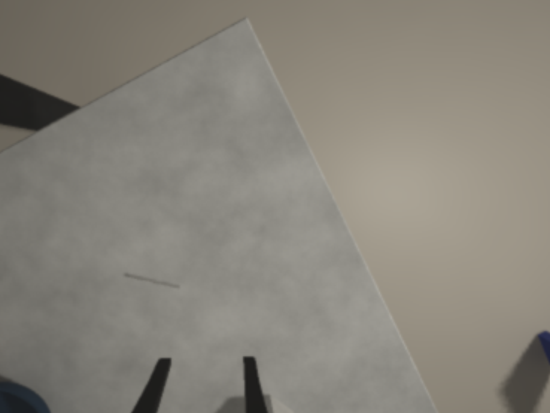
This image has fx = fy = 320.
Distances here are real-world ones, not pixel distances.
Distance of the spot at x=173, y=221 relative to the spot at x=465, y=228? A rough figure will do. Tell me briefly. About 115 centimetres.
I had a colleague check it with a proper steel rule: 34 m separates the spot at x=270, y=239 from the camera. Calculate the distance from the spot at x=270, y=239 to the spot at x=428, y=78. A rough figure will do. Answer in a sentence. That's roughly 101 centimetres.
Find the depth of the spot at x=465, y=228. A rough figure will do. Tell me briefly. 119 centimetres or so.
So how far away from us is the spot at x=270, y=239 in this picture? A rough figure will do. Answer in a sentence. That 34 m doesn't fit this picture. I'd estimate 34 centimetres.
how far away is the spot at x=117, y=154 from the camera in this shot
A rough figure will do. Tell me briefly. Approximately 31 centimetres.
